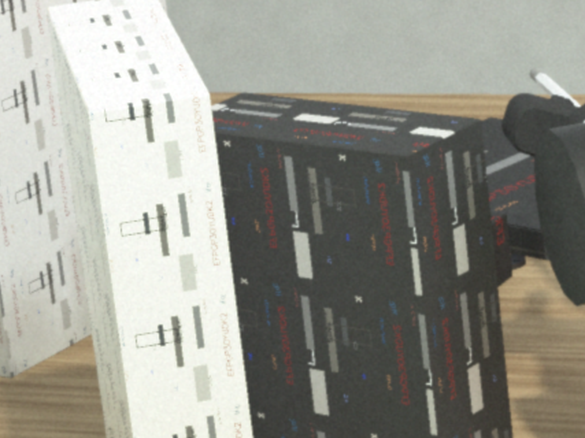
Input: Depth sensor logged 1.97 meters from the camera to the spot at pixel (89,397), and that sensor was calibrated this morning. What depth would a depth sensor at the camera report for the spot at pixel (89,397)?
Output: 1.97 meters.
